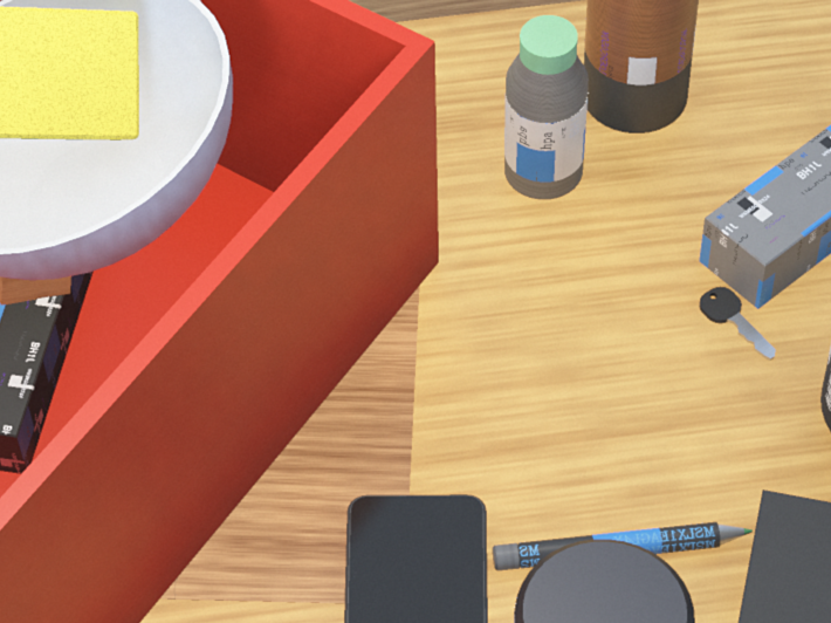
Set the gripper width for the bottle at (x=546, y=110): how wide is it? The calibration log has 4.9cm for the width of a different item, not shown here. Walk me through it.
Distance from the camera: about 123.8 cm
Opposite edges: (506, 106), (585, 108)
Apparent span = sqrt((585 - 506)^2 + (108 - 106)^2) = 79 px
Focal length: about 2340 px
Real span = distance from the camera * apparent span / focal length = 123.8 * 79 / 2340 = 4.2 cm
